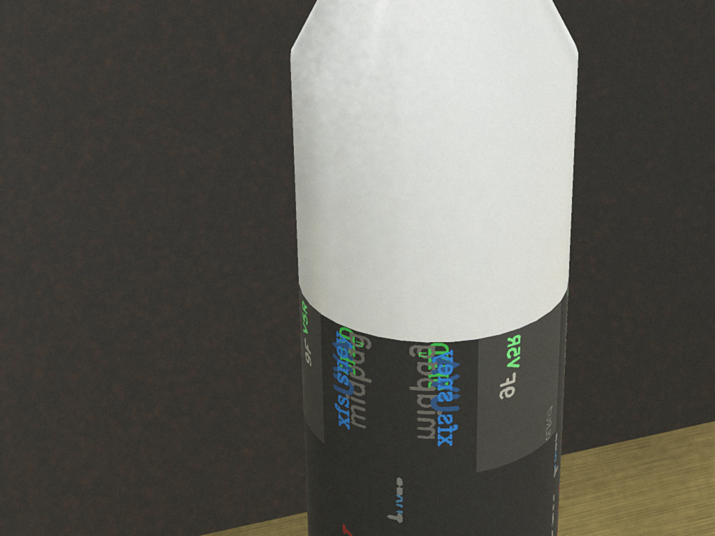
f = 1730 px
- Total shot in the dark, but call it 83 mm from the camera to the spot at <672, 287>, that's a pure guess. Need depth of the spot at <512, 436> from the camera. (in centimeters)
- 55.2cm.
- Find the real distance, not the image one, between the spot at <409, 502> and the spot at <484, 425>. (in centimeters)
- 3.7cm.
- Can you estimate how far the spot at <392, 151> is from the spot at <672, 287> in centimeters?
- 70.1cm.
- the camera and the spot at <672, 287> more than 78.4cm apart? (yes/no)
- Yes.
